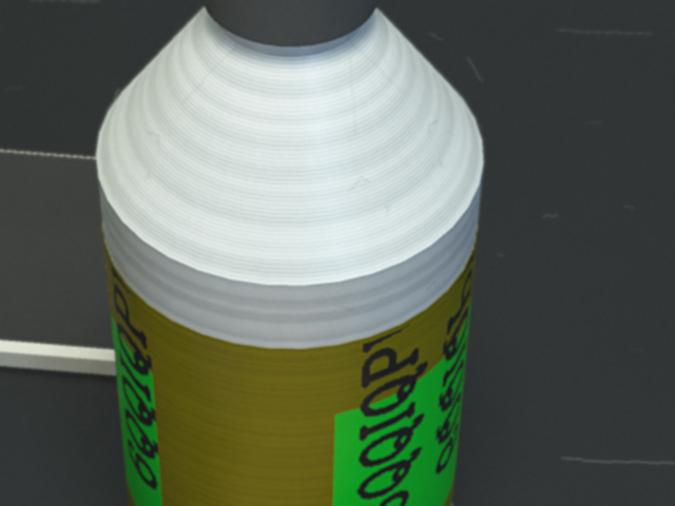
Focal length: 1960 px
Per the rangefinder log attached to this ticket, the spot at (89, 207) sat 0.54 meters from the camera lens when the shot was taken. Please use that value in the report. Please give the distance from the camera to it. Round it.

0.54 meters.

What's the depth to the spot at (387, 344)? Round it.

That's 0.38 meters.

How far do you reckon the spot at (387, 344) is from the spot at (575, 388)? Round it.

Straight line: 0.14 meters.

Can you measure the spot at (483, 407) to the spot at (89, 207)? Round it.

It comes to 0.12 meters.

